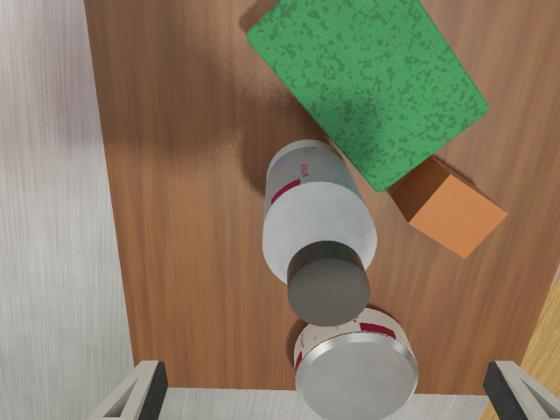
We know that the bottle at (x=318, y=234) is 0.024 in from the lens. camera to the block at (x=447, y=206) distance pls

approximately 8.8 in

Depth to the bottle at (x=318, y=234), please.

That 0.024 in doesn't fit this picture. I'd estimate 6.3 in.

